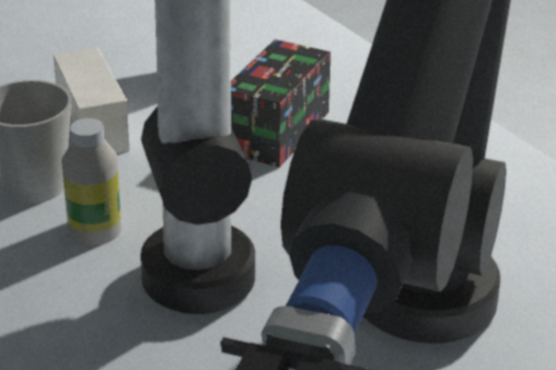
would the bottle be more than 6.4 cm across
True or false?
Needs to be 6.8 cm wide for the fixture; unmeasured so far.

false

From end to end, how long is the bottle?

12.2 cm

